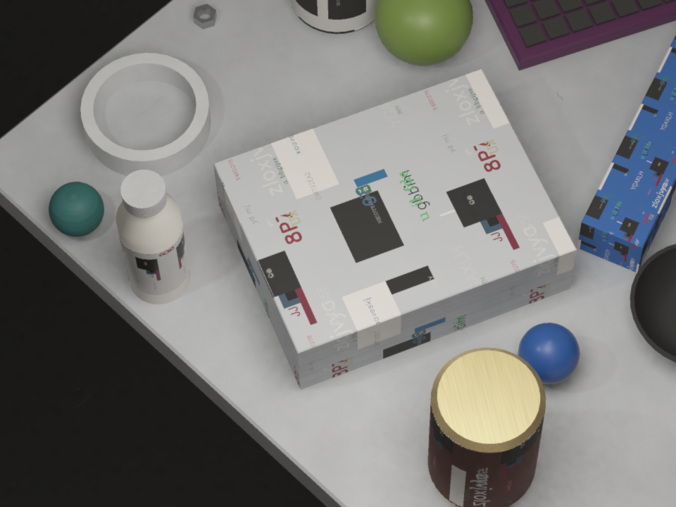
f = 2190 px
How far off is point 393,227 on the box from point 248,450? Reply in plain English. Just about 3 ft.
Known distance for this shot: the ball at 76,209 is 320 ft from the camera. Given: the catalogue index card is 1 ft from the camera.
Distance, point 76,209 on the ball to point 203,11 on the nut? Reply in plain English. Around 0.7 ft.
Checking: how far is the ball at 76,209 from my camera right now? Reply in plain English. Roughly 5.1 ft. The 320 ft figure must have the wrong number or unit.
